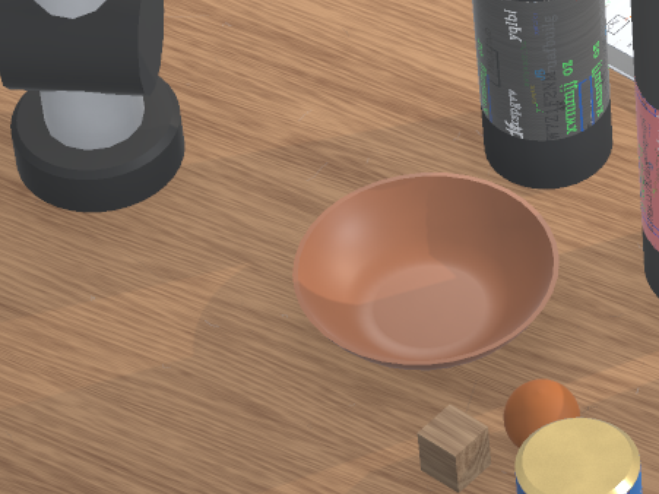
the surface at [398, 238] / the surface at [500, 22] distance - 15cm
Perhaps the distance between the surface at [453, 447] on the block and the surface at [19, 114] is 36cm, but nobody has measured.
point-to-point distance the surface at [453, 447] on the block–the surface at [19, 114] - 37cm
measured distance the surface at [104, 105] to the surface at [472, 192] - 22cm
